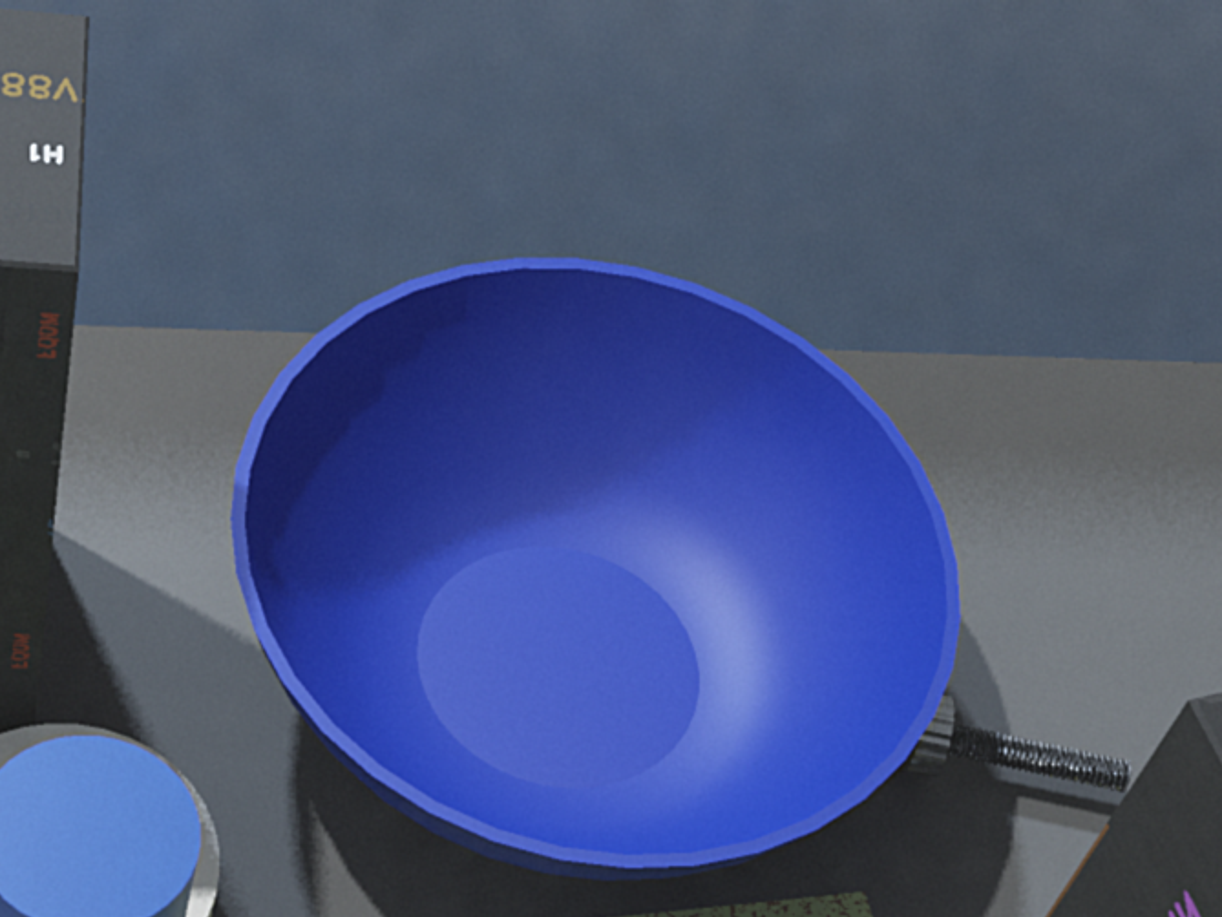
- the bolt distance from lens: 71.6 centimetres
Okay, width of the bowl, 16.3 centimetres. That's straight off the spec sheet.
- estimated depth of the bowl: 73.8 centimetres
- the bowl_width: 16.3 centimetres
